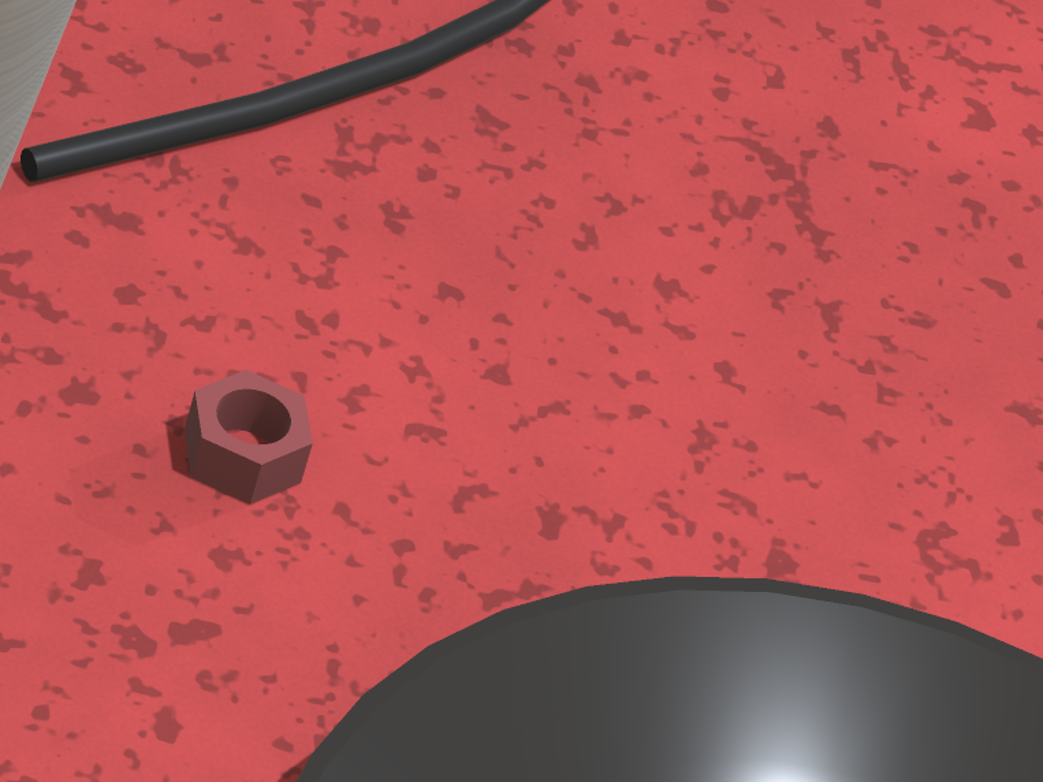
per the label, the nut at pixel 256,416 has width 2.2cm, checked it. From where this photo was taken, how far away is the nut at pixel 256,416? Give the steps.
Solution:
Physical size ≈ 2.2 cm, as given
Edge pixels: (189, 410), (306, 463)
Apparent size = √((306 − 189)² + (463 − 410)²) = 128 px
Focal length ≈ 4560 px
Distance from the camera = focal length × physical size ÷ apparent size = 4560 × 2.2 ÷ 128 = 78.4 cm
